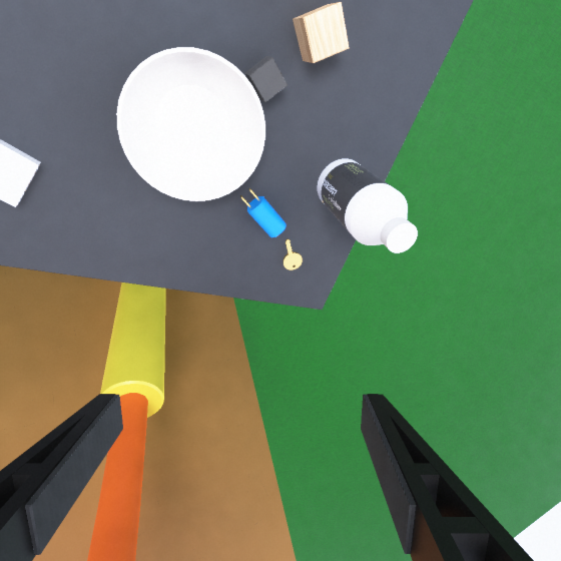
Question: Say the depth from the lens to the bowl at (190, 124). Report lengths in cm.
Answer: Approximately 36 cm.

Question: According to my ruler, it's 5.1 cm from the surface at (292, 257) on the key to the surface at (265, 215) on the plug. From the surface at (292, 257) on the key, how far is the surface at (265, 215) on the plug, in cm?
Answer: 5.1 cm.

